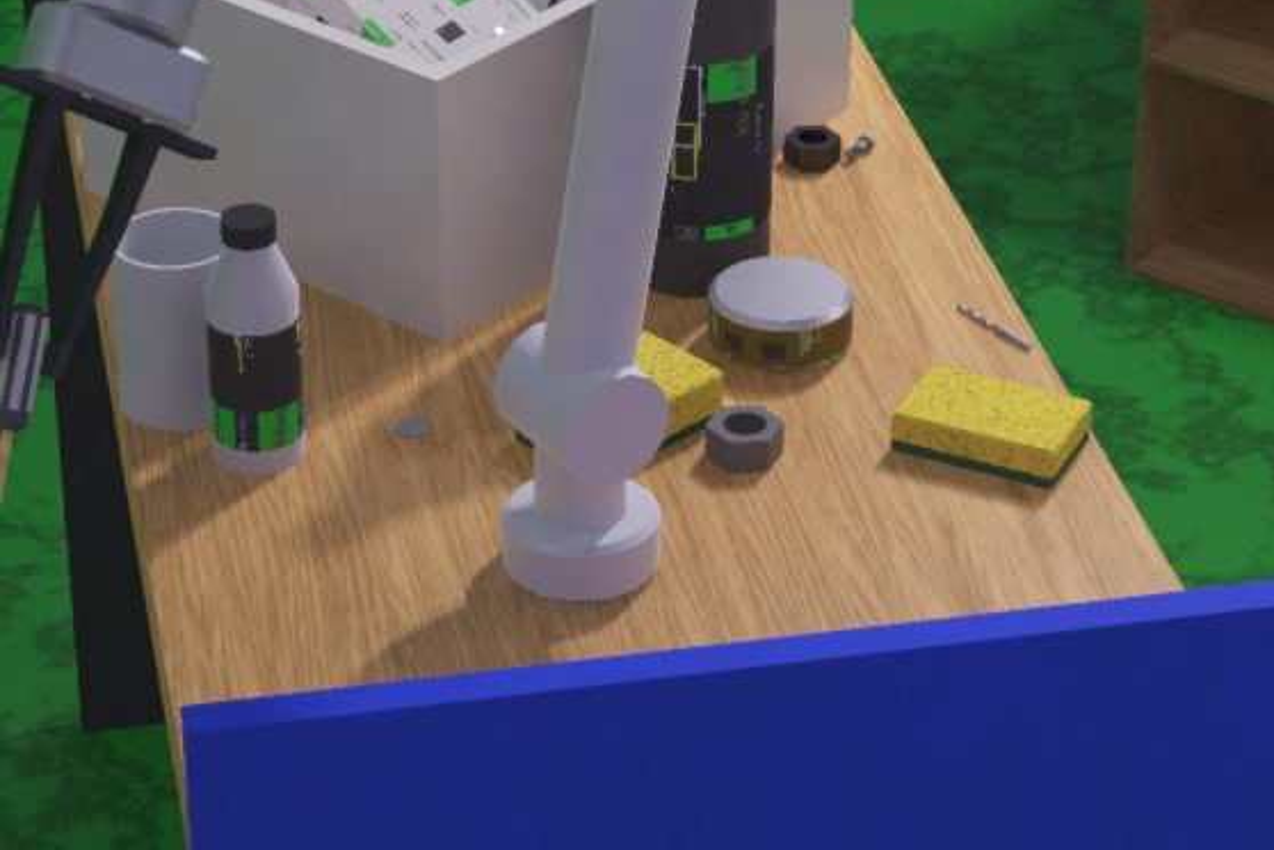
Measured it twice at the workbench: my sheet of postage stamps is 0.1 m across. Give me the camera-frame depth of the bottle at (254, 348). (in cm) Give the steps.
Actual size ≈ 4.9 cm
Edge pixels: (209, 341), (300, 337)
Size in the image = √((300 − 209)² + (341 − 337)²) = 91 px
Focal length ≈ 3860 px
Distance from the camera = focal length × actual size / size in the image = 3860 × 4.9 / 91 = 207.8 cm
